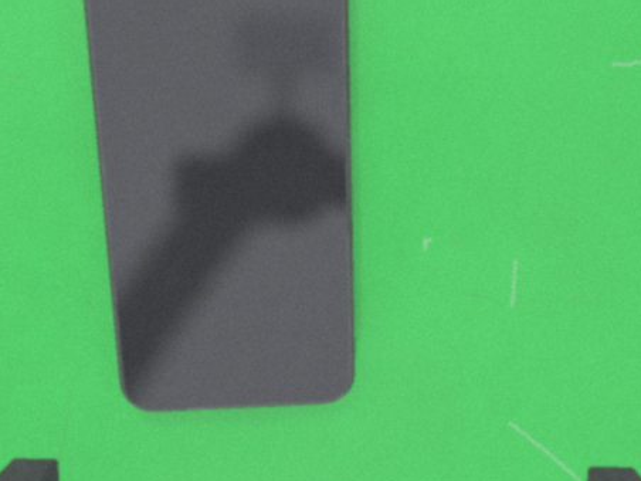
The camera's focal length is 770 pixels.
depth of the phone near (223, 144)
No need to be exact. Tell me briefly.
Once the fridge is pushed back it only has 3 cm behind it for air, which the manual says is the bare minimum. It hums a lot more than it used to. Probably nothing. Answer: That's 23 cm.
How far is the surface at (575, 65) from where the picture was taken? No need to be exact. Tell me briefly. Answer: 23 cm from the camera.
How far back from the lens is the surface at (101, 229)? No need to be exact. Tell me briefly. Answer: 24 cm or so.
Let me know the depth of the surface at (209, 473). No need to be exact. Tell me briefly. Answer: Its depth is about 26 cm.
